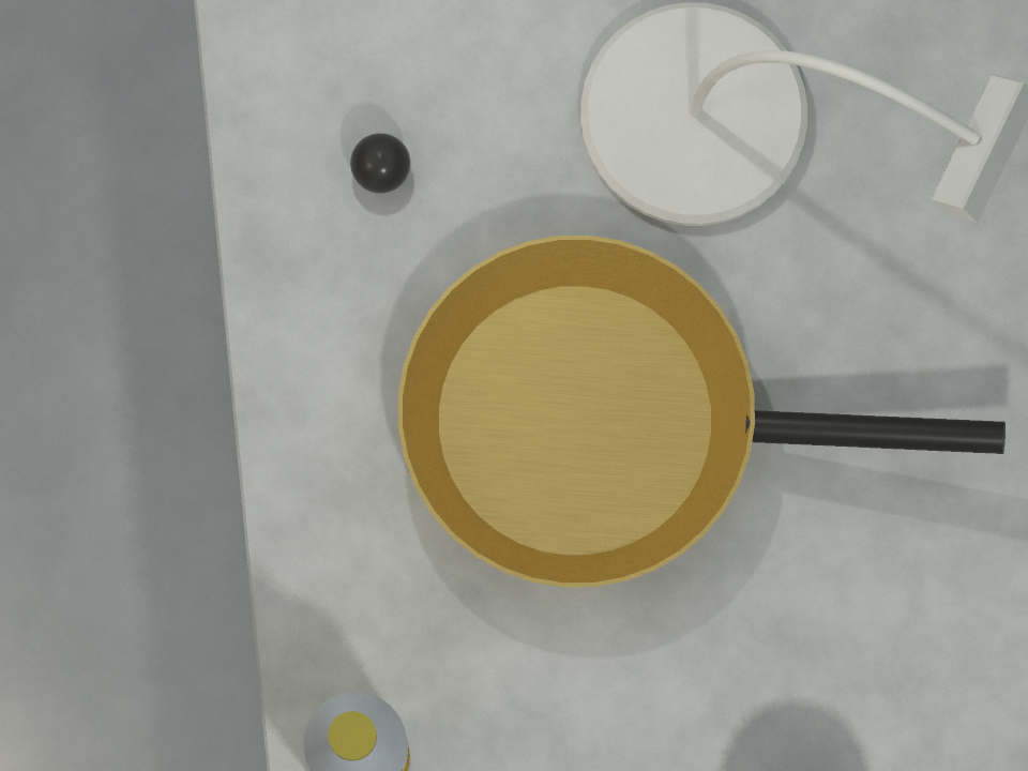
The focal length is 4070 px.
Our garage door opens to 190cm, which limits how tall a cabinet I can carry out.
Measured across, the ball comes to 4cm.
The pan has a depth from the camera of 277cm.
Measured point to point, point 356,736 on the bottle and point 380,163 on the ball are 43cm apart.
